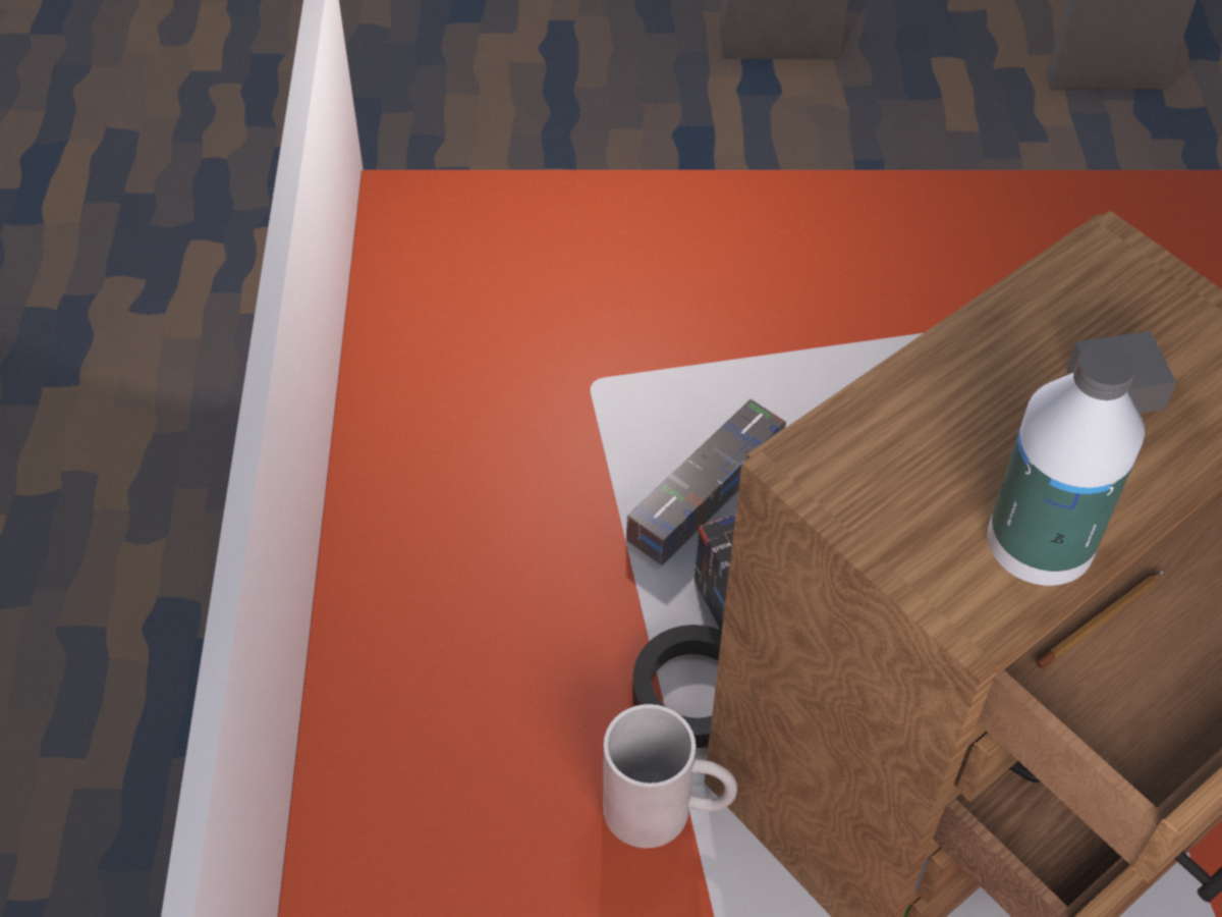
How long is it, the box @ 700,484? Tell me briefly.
Roughly 7.4 in.
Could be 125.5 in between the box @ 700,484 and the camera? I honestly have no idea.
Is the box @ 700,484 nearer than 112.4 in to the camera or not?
yes
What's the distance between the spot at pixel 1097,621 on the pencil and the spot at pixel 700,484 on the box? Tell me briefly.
Roughly 20.8 in.
